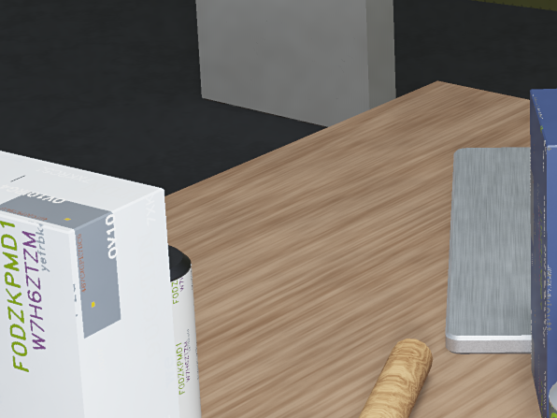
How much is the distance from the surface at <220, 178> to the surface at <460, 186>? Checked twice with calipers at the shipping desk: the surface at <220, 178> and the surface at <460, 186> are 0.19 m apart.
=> Based on your figure, 0.19 m.
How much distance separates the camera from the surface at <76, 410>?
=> Depth: 0.946 m.
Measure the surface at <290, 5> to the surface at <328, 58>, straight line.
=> I get 0.117 m.
